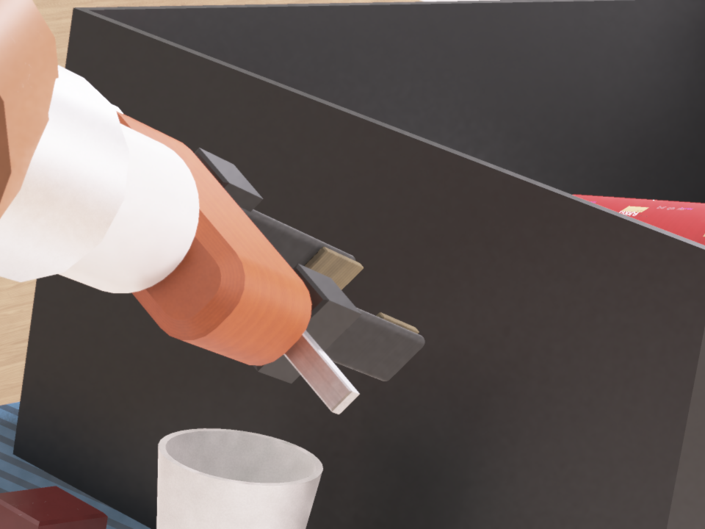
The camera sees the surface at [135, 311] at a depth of 1.5 m.
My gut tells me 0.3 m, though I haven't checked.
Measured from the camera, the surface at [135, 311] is 1.5 m away.
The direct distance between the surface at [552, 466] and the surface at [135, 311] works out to 0.3 m.
